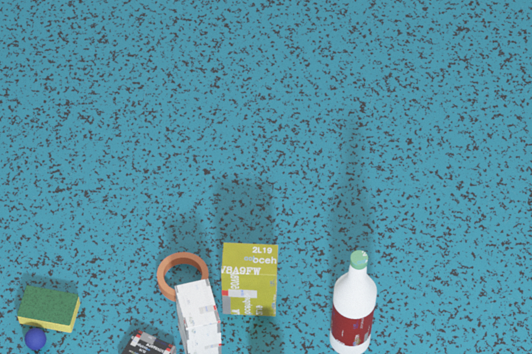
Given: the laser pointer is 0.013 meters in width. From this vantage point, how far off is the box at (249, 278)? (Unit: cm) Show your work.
Physical size ≈ 10.1 cm
Edges: (221, 278), (276, 280)
Size in the image = √((276 - 221)² + (280 - 278)²) = 55 px
Focal length ≈ 1460 px
Distance from the camera = focal length × physical size / size in the image = 1460 × 10.1 / 55 = 268.1 cm
